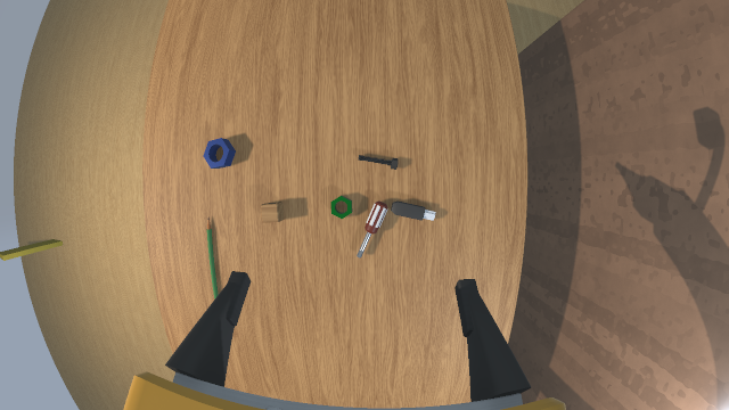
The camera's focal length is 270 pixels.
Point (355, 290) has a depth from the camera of 36.6 cm.
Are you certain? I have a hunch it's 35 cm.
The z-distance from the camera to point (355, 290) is 36.6 cm.
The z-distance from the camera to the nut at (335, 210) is 34.3 cm.
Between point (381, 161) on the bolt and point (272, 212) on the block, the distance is 15.1 cm.
